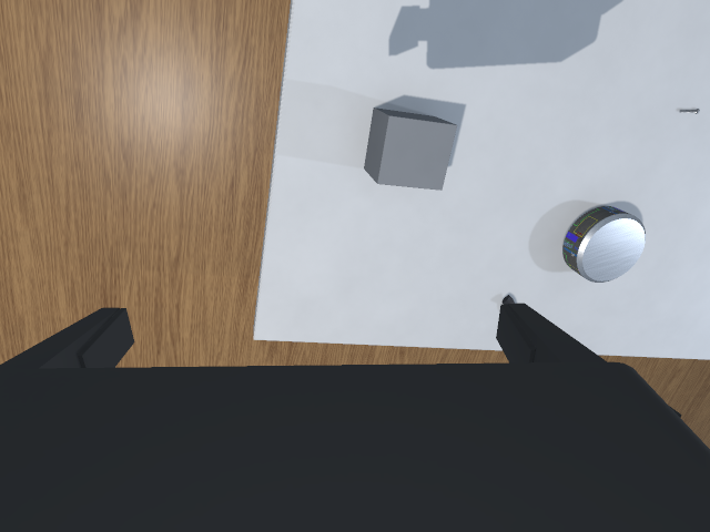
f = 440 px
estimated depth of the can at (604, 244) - 19.3 inches.
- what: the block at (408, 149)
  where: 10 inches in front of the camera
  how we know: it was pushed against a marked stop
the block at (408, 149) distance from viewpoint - 10 inches.
